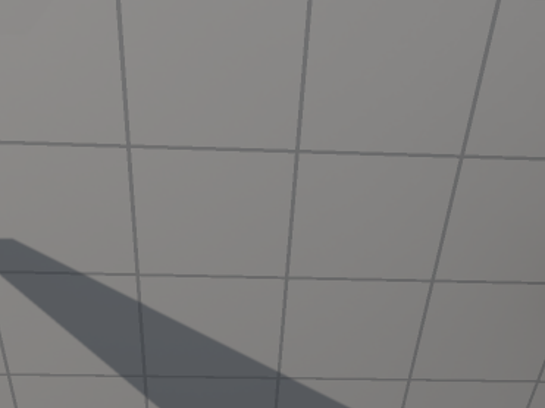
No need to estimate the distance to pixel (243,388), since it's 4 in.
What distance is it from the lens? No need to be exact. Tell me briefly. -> 4 in.
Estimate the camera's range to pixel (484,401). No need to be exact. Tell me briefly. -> Depth: 4 in.
